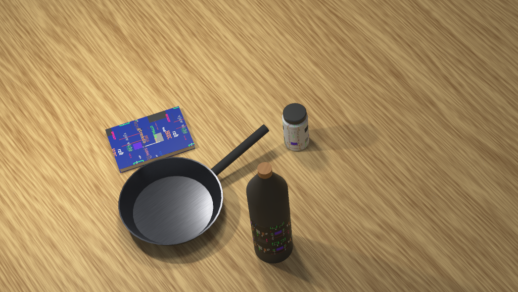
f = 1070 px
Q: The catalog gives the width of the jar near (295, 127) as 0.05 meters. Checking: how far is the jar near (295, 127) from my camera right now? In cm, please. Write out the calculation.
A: Physical size ≈ 5.0 cm (as stated)
Edges: (283, 127), (307, 126)
Size in the image = √((307 - 283)² + (127 - 126)²) = 24 px
Depth = focal length · physical size / size in the image = 1070 · 5.0 / 24 = 222.9 cm
